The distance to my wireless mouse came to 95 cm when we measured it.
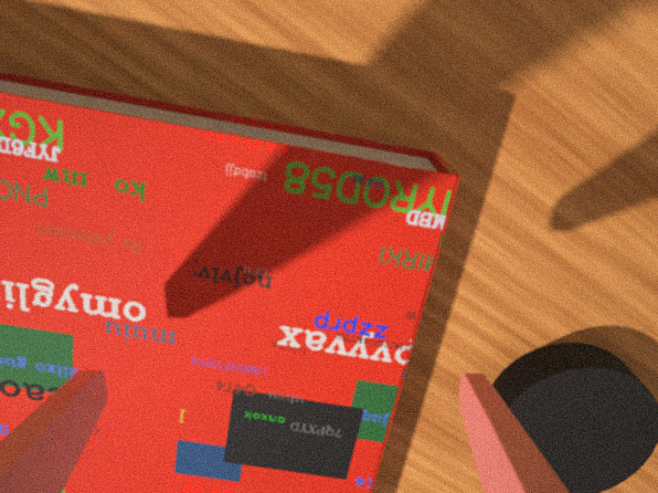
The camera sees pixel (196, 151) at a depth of 11 cm.
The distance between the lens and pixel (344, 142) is 14 cm.
